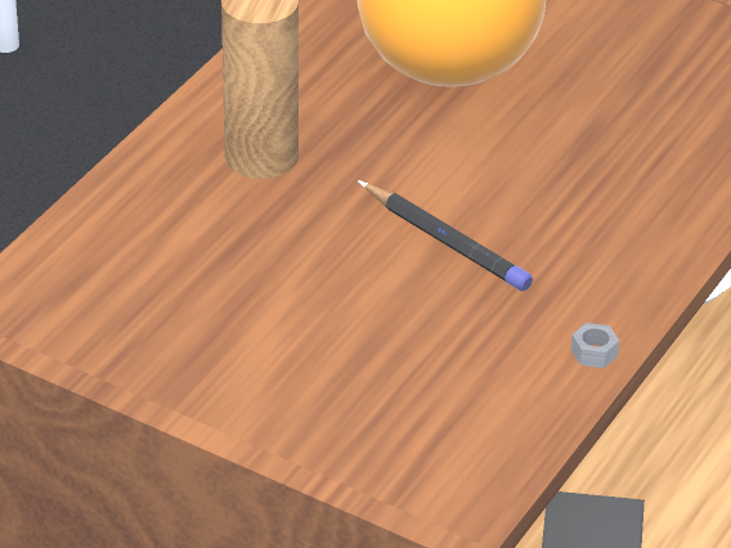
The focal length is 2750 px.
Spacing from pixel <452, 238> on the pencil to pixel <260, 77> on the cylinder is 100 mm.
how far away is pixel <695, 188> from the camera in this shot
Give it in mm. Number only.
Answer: 1133
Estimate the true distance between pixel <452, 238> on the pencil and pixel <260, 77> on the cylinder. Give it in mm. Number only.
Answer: 100
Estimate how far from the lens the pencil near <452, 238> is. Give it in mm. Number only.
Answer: 1096
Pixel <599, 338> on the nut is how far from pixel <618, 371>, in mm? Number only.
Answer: 16
